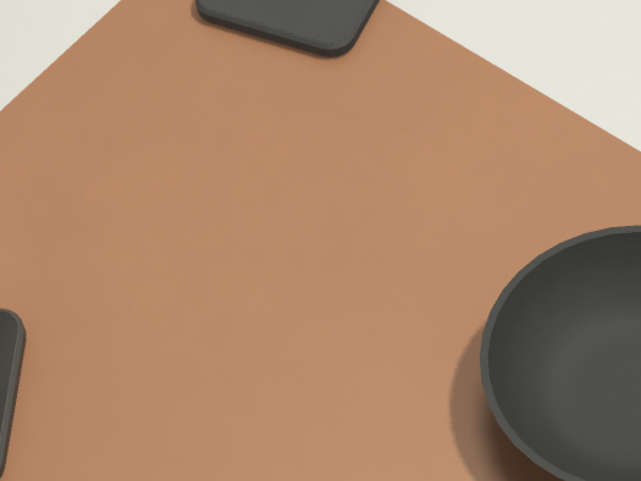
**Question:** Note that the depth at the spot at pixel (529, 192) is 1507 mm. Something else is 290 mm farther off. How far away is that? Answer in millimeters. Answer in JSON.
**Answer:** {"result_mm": 1797}

